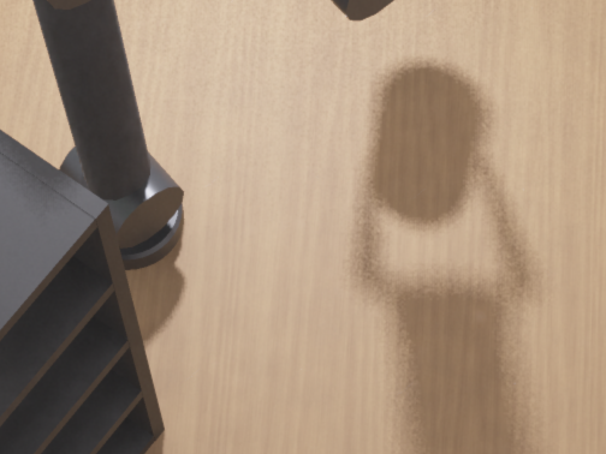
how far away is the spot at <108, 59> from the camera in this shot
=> 2.08 meters
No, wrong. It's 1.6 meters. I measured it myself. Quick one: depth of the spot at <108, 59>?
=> 1.6 meters
